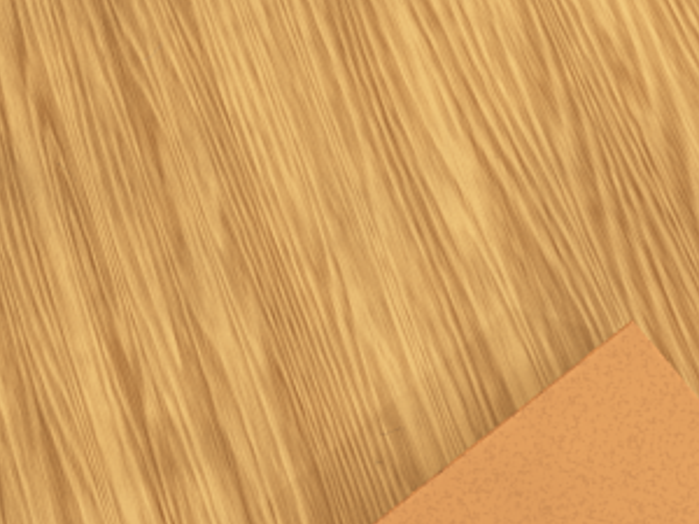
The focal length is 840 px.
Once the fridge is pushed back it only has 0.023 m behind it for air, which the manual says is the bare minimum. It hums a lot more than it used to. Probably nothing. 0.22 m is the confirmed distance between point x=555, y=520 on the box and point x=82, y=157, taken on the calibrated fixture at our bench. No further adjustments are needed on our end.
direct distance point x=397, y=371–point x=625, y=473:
0.085 m.
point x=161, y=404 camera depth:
0.297 m.
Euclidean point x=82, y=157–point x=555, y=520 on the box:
0.22 m.
